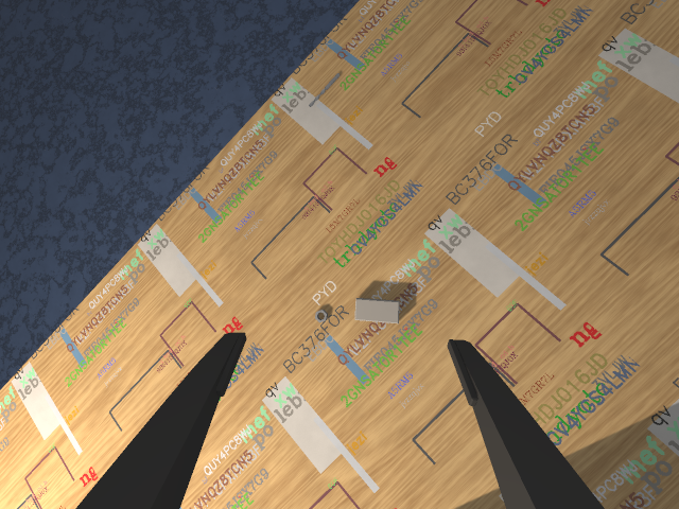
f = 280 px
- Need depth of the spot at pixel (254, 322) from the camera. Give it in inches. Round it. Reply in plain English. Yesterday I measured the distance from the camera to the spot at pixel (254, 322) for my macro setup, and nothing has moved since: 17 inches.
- You said it's 17 inches.
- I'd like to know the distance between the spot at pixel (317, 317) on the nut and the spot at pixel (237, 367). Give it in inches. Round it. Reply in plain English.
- Straight line: 6 inches.
